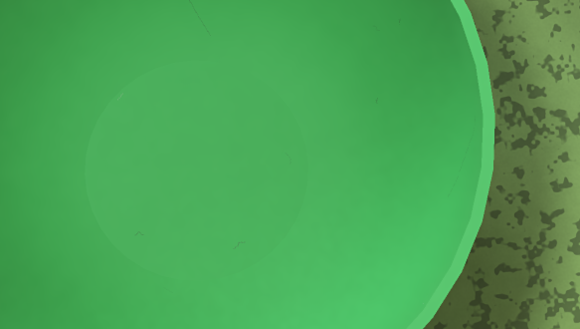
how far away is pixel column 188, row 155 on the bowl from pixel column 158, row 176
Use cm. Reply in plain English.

The segment joining pixel column 188, row 155 on the bowl and pixel column 158, row 176 has a length of 1cm.

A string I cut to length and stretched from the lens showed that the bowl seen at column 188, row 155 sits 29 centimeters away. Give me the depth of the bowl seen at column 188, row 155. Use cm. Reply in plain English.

Relative to the camera, the bowl seen at column 188, row 155 sits at a depth of 29cm.

